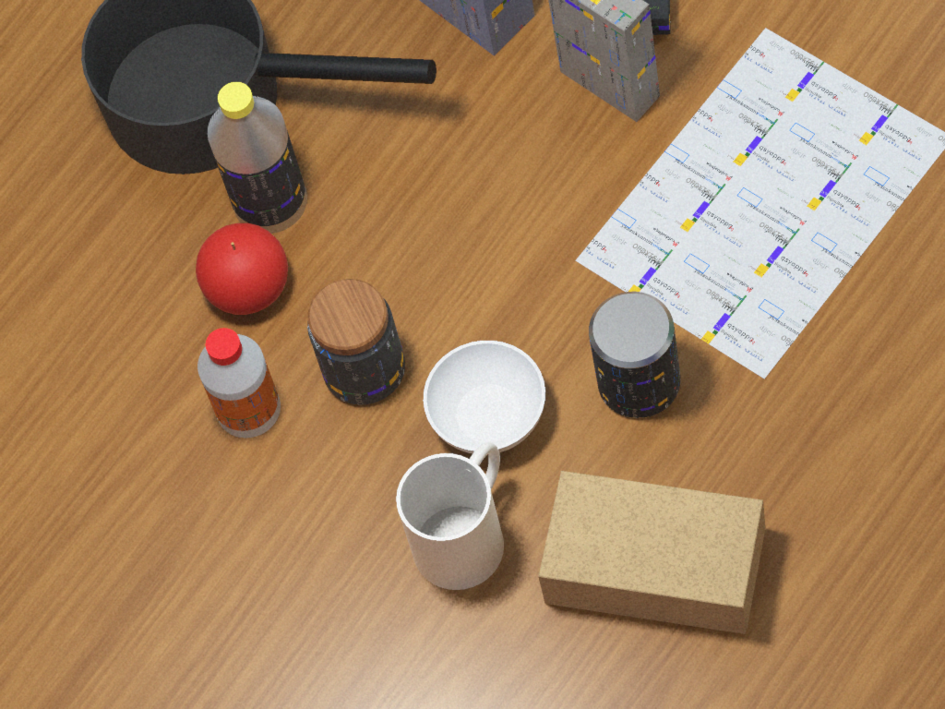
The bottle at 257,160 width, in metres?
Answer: 0.07 meters
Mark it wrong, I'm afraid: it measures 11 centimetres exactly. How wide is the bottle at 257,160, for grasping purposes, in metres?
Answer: 0.11 meters
